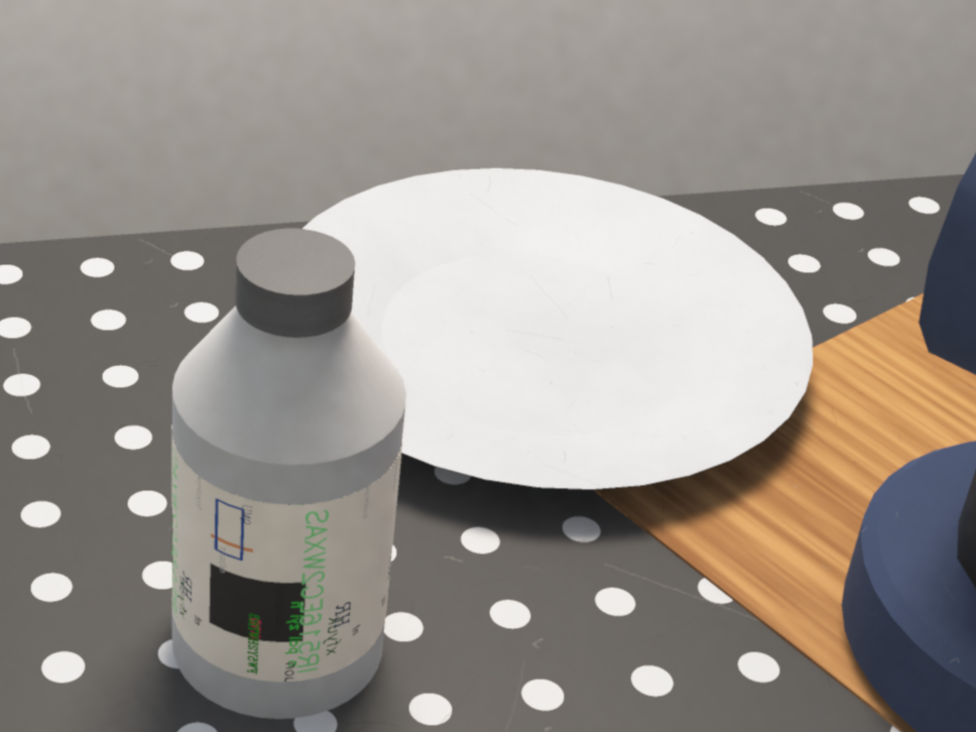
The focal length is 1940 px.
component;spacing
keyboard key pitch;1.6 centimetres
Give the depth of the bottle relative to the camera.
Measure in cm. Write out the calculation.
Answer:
Actual size: about 6.0 cm
Edges: (171, 471), (398, 475)
Apparent size = sqrt((398 - 171)^2 + (475 - 471)^2) = 227 px
Depth = focal length * actual size / apparent size = 1940 * 6.0 / 227 = 51.3 cm
